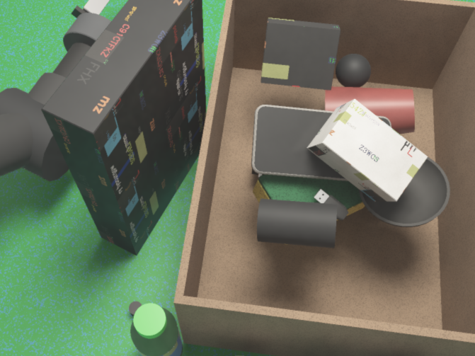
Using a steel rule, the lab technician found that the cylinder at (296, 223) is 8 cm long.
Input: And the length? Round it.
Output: 8 cm
